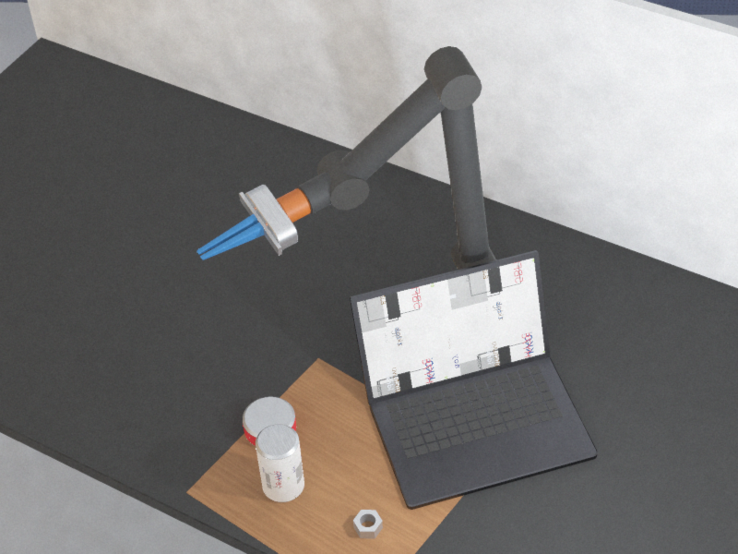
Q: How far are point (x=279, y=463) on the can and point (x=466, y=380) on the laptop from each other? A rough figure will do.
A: 0.4 m
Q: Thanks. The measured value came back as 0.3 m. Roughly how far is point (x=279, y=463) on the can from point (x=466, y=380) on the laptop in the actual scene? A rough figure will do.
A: 0.3 m
